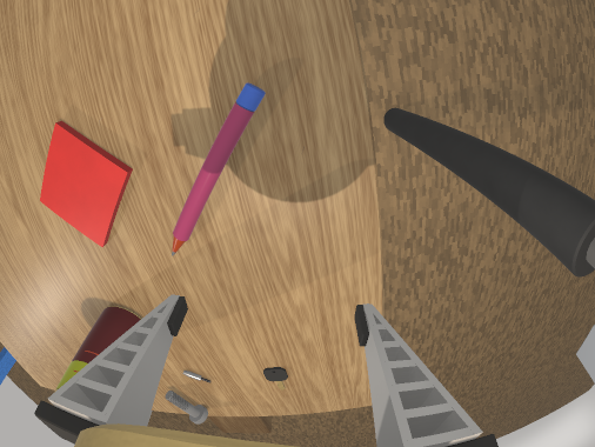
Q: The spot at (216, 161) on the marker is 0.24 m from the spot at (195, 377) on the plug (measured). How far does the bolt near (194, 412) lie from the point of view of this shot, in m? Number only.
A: 0.298
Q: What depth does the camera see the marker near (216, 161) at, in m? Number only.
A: 0.161
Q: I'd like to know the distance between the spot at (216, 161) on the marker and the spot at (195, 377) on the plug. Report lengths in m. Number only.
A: 0.24
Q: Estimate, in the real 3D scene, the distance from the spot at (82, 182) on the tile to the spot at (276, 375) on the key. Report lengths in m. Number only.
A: 0.249
